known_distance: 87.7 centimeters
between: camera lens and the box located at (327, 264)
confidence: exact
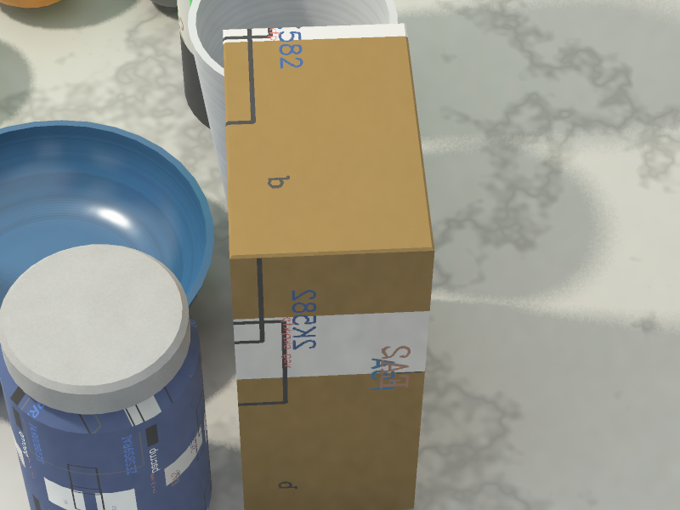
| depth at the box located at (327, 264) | 87.7 centimeters |
